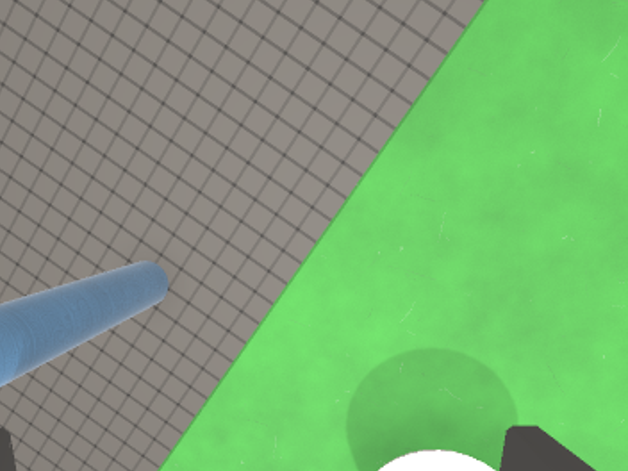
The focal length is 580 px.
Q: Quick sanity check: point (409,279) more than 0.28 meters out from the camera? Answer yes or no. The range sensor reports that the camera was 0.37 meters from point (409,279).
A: Yes.
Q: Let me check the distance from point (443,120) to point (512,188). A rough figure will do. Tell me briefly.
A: The Euclidean distance from point (443,120) to point (512,188) measures 0.06 meters.
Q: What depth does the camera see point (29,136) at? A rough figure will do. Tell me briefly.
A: Relative to the camera, point (29,136) sits at a depth of 1.06 meters.
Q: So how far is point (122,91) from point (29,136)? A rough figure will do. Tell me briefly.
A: The direct distance between point (122,91) and point (29,136) works out to 0.2 meters.
